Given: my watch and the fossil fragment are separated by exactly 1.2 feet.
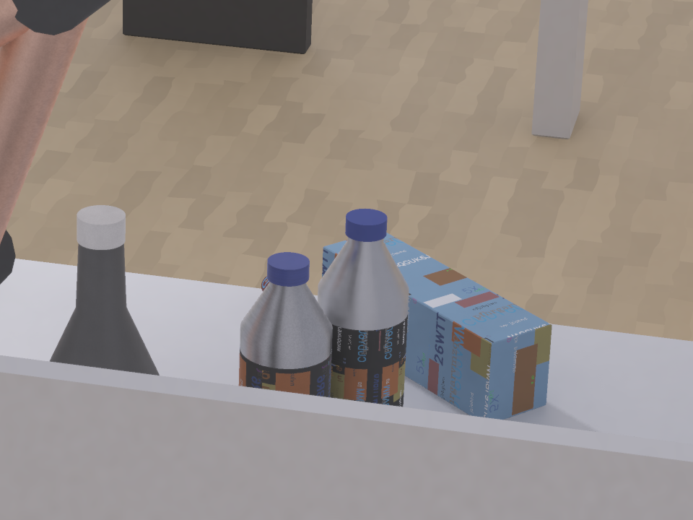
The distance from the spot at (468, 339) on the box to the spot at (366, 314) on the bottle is 0.4 feet.
